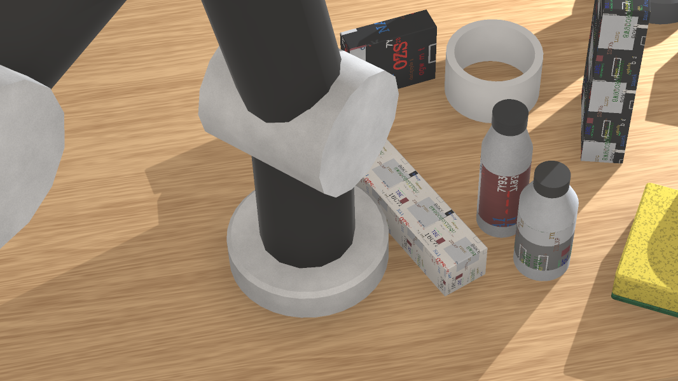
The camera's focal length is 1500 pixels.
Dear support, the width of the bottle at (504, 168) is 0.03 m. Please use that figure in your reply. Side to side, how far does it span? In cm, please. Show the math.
Physical size = 3.0 cm (from the question)
Answer: 3.0 cm
